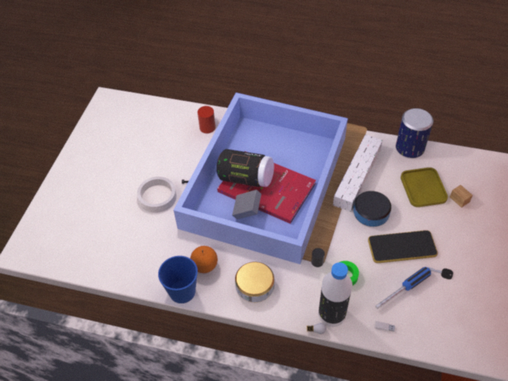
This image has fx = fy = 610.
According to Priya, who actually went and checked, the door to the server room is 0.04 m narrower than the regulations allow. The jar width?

0.07 m

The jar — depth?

1.43 m

